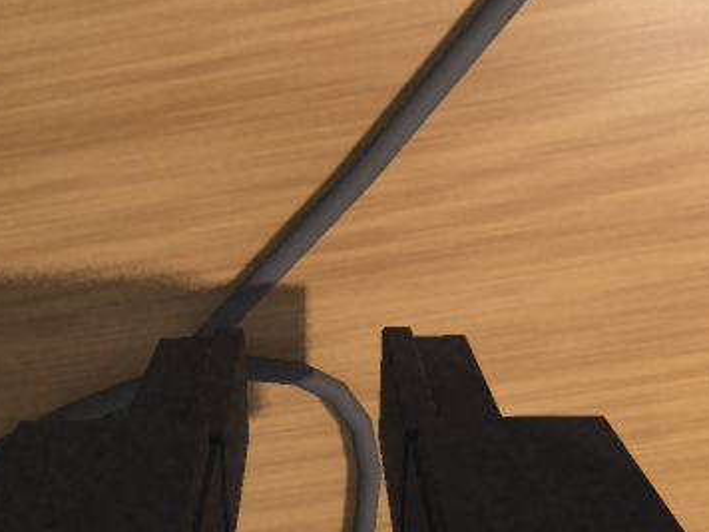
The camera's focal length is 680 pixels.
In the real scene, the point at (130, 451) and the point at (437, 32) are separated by 101 millimeters, point to point.
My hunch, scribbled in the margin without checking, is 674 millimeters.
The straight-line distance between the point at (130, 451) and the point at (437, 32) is 101 millimeters.
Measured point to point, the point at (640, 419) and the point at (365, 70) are 111 millimeters apart.
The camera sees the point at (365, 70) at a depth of 141 millimeters.
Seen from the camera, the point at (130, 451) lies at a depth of 80 millimeters.
